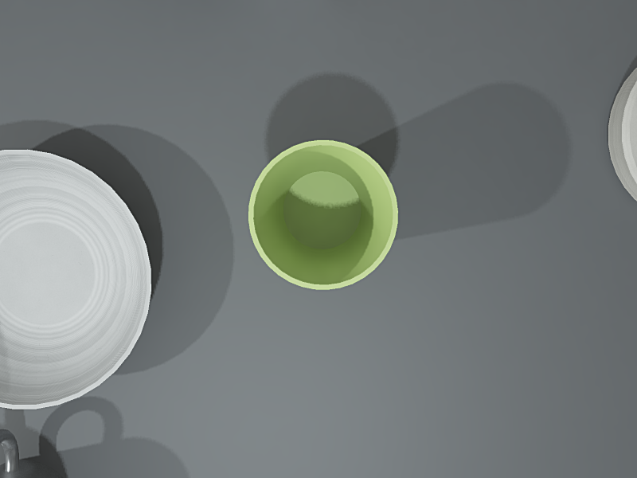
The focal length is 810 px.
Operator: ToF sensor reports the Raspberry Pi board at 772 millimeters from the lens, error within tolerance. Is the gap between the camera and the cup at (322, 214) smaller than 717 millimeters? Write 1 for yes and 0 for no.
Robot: 1
